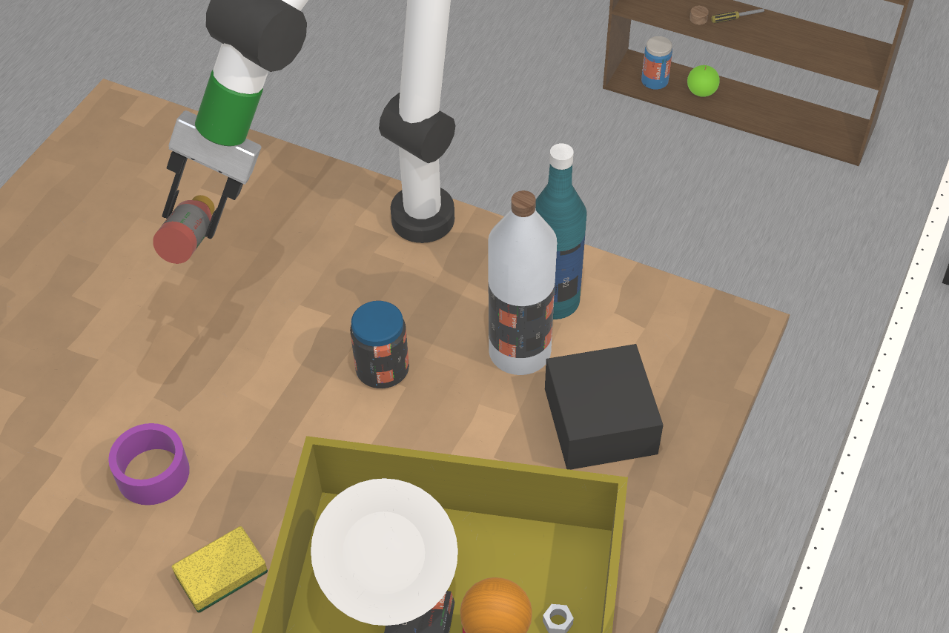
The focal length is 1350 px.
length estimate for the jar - 0.12 m
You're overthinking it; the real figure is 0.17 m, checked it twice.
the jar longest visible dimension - 0.17 m
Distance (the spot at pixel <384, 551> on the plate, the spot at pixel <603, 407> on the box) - 0.48 m
